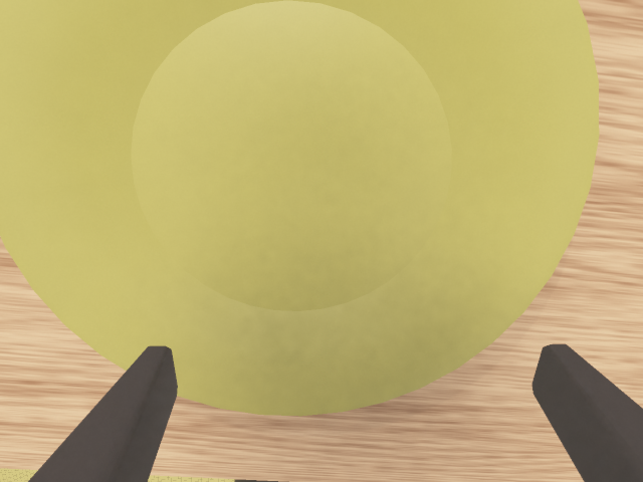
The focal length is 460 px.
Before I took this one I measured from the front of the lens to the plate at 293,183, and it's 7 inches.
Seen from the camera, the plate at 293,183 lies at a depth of 7 inches.
